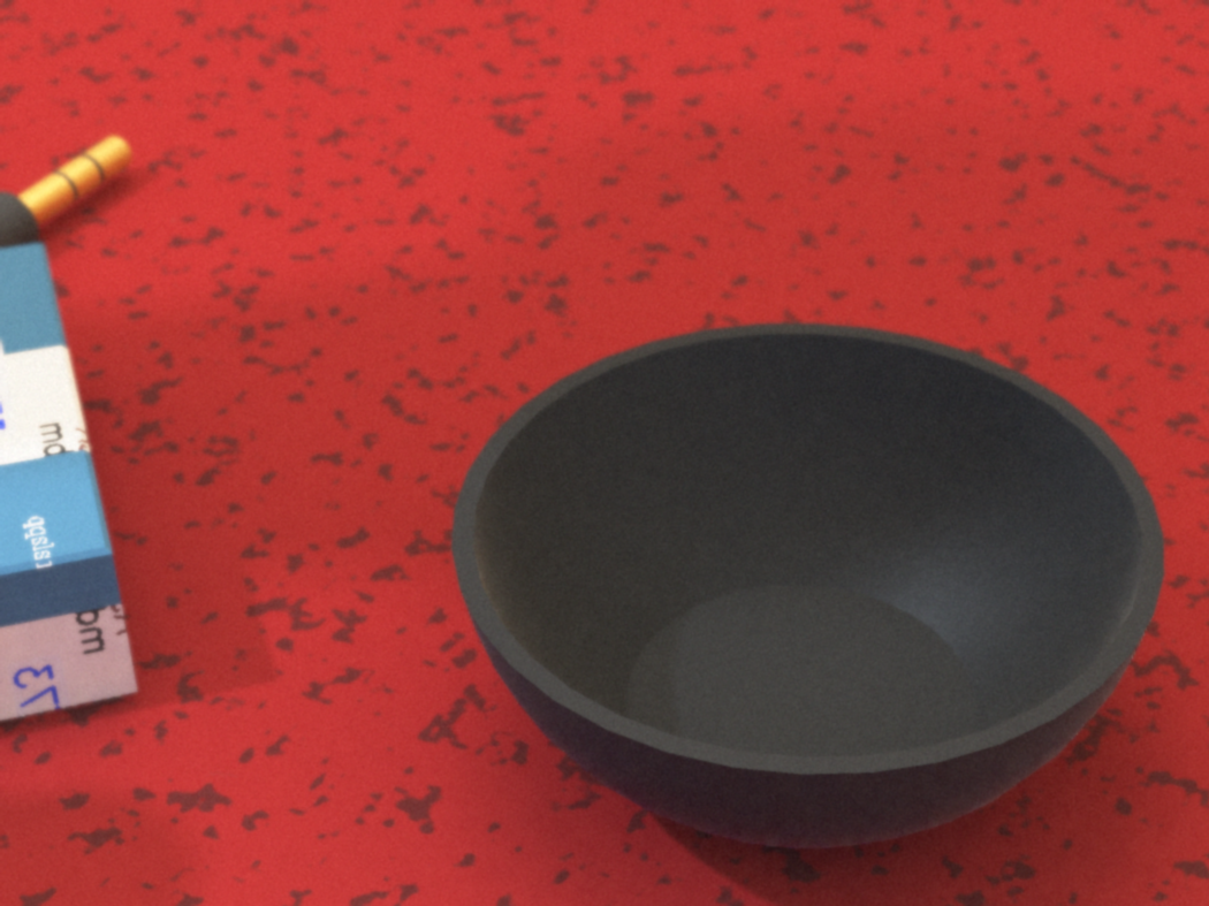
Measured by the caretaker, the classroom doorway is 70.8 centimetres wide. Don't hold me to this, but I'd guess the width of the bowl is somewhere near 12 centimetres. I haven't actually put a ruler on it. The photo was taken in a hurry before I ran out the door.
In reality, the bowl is 9.5 centimetres wide.
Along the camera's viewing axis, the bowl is 37.7 centimetres out.
